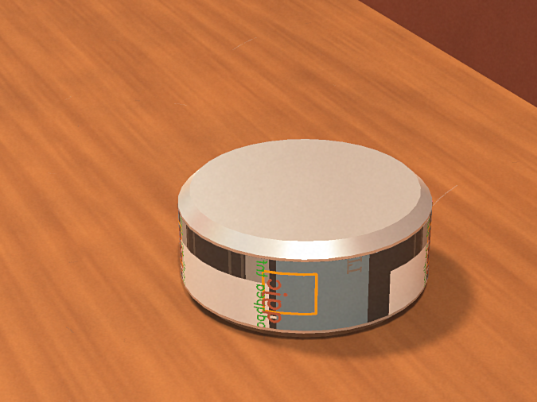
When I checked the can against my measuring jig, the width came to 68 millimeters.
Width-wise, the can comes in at 68 millimeters.
